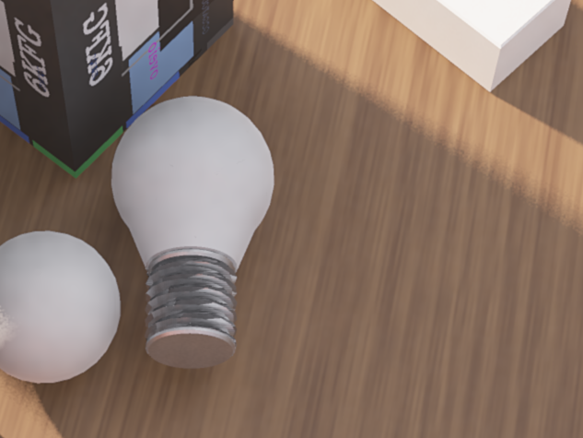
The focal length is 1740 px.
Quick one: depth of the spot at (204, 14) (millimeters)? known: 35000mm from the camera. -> 35000mm can't be right. It looks like about 540mm.
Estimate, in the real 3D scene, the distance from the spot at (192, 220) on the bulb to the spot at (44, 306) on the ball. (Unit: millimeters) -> Around 48mm.
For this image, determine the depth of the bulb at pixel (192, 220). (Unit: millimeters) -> That's 484mm.
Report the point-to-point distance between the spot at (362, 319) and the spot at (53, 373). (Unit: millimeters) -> The distance is about 95mm.
